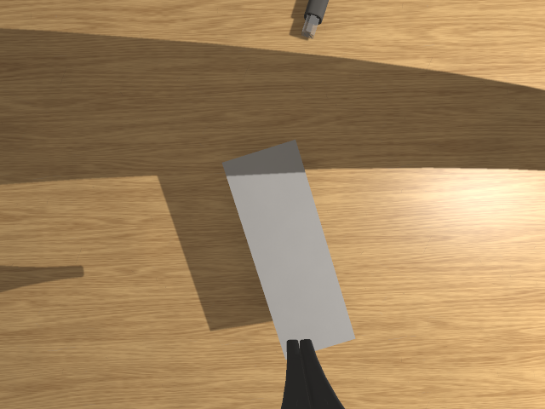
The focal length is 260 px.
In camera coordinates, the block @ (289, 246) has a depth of 7.7 inches.
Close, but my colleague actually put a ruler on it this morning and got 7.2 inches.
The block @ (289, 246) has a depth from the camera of 7.2 inches.
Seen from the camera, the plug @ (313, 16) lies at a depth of 8.5 inches.
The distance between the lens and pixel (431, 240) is 9.5 inches.
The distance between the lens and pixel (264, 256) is 7.2 inches.
